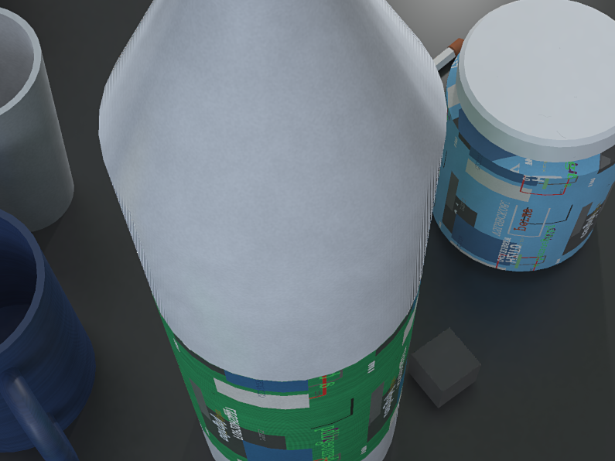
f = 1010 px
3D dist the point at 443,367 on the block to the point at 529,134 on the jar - 0.112 m
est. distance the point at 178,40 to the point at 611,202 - 0.346 m
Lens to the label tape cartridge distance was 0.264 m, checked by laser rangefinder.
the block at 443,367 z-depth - 0.445 m
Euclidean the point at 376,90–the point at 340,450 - 0.191 m
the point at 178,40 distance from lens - 0.214 m
